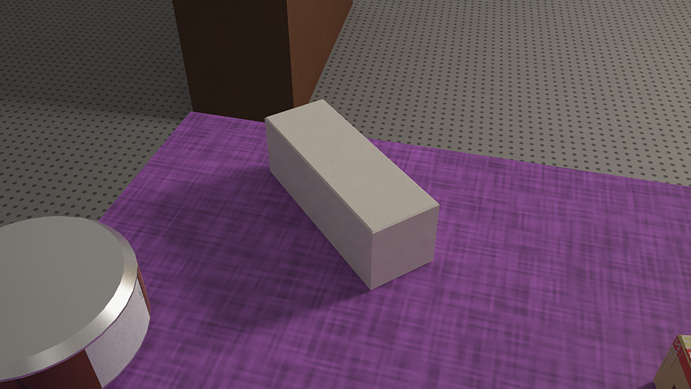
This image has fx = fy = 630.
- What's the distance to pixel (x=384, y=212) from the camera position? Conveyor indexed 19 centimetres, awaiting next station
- It's 27.3 centimetres away.
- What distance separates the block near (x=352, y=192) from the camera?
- It's about 28.4 centimetres away.
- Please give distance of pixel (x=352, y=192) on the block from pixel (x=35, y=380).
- Straight line: 14.5 centimetres.
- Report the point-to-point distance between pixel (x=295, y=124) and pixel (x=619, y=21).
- Estimated: 200.1 centimetres.
